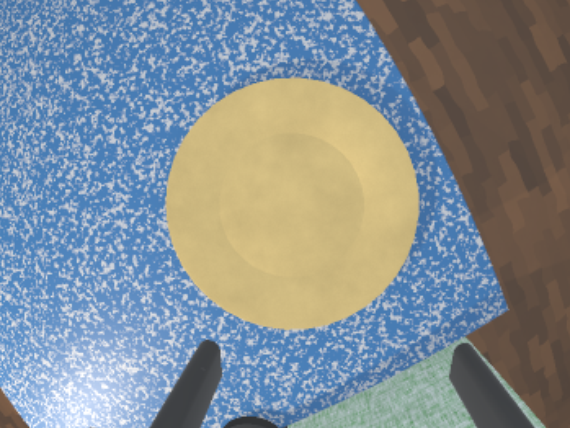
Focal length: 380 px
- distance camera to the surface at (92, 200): 42 cm.
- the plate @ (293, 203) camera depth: 40 cm.
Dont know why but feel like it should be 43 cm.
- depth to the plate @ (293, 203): 40 cm.
